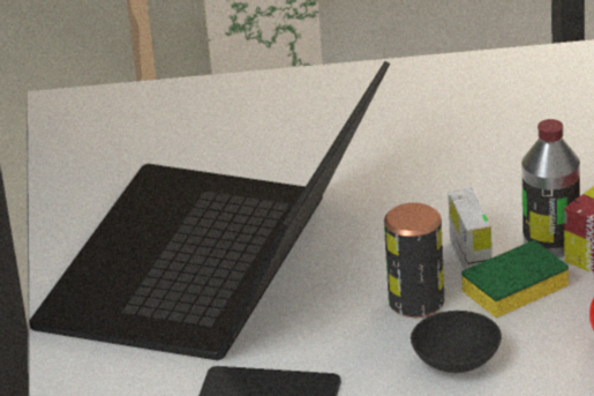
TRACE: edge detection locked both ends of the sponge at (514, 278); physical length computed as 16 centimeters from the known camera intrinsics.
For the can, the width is 9 centimeters.
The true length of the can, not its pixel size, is 18 centimeters.
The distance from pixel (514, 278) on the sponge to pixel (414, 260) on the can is 18 centimeters.
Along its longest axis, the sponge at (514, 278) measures 16 centimeters.
